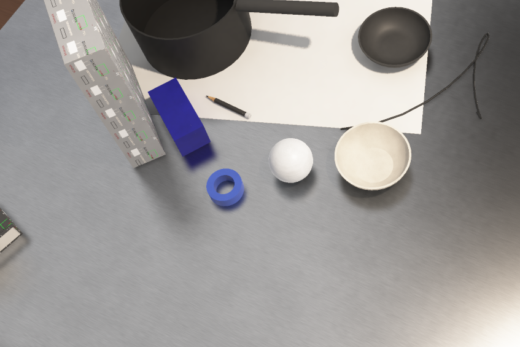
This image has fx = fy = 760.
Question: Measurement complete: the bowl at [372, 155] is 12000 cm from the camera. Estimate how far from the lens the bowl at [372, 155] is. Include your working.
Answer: 12000 cm can't be right, so I'll go by the picture.
True span ≈ 11.3 cm
Opposite edges: (334, 155), (411, 155)
Apparent span = 411 - 334 = 77 px
Distance from the camera = focal length · true span / apparent span = 760 · 11.3 / 77 = 111.5 cm
